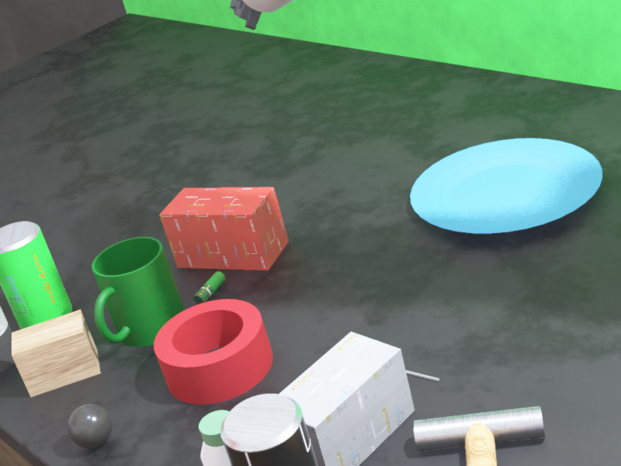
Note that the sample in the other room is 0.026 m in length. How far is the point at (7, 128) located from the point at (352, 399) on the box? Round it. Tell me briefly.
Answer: About 1.19 m, straight-line.
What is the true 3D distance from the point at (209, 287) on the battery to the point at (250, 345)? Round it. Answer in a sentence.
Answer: They're about 0.19 m apart.
